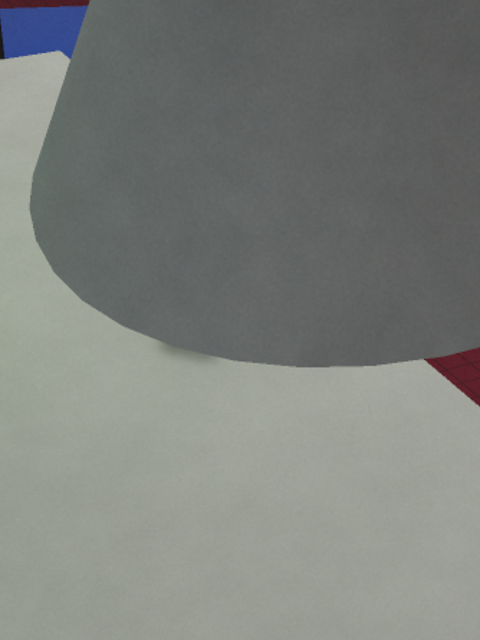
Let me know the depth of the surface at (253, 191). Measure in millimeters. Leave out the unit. 233
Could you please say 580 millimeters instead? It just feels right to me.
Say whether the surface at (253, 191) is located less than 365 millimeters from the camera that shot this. Yes
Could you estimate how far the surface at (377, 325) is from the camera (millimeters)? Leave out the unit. 232
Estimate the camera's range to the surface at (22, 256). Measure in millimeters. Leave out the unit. 586
